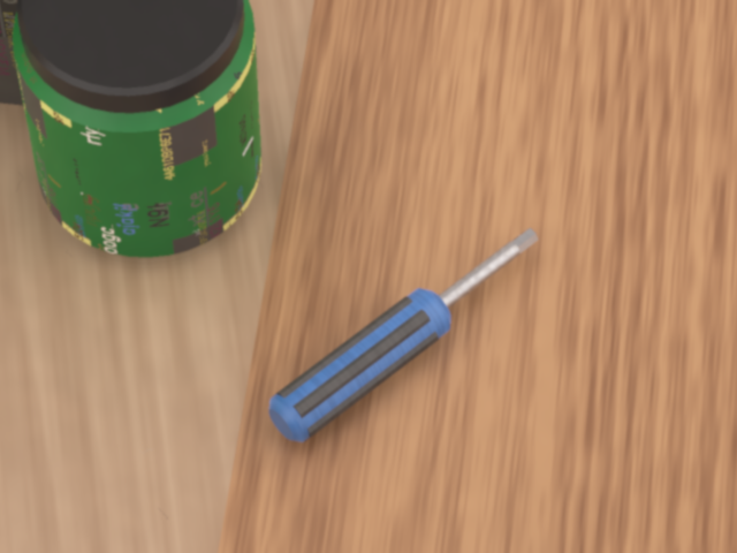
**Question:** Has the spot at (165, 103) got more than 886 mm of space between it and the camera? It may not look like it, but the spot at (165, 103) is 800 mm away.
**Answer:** no

